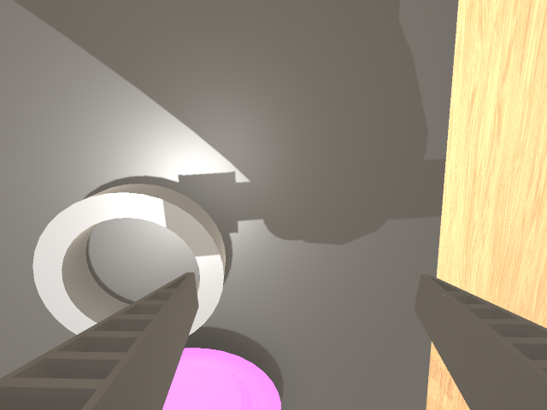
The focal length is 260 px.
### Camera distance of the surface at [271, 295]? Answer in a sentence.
I'd estimate 195 mm.

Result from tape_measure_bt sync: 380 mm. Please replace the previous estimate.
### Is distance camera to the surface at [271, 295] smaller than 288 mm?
No

